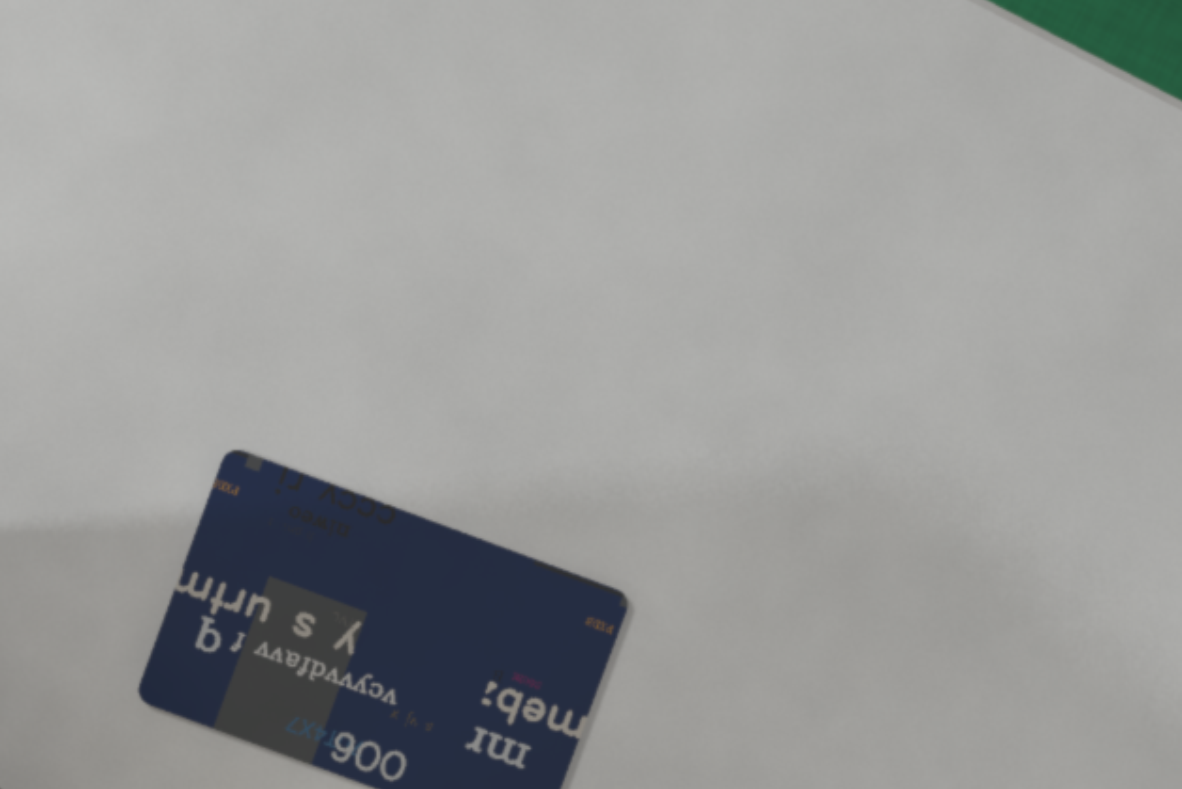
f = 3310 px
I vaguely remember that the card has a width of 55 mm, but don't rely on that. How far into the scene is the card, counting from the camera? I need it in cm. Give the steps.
Real size ≈ 5.4 cm
Opposite edges: (336, 772), (430, 519)
Apparent size = √((430 - 336)² + (772 - 519)²) = 270 px
Depth = focal length × real size / apparent size = 3310 × 5.4 / 270 = 66.2 cm
